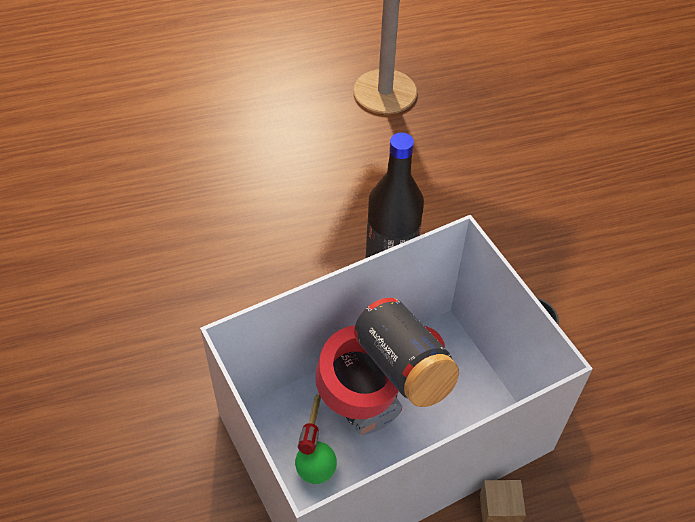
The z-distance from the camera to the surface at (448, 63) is 165.6 centimetres.
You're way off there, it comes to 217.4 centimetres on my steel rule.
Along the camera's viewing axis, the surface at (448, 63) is 217.4 centimetres out.
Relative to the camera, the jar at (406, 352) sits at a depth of 132.8 centimetres.
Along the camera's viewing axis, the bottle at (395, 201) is 153.3 centimetres out.
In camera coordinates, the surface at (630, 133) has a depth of 203.9 centimetres.
